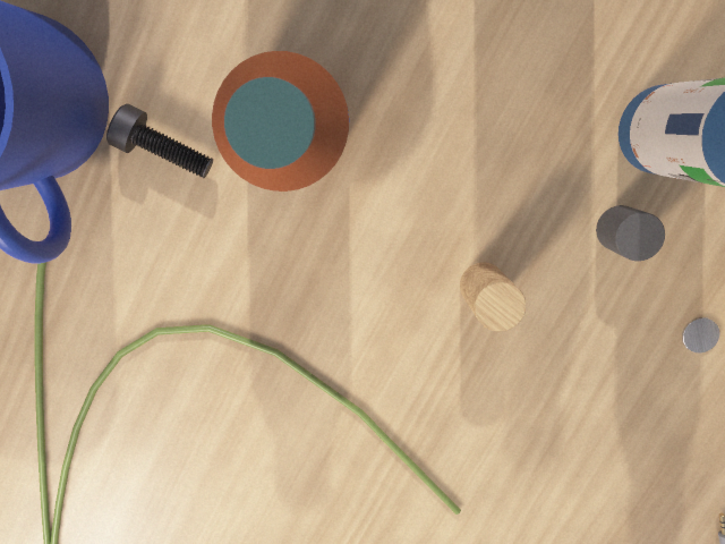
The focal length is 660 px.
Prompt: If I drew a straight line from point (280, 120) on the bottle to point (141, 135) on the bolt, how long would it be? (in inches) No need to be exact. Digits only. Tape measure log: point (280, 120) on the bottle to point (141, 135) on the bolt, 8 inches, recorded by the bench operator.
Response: 8

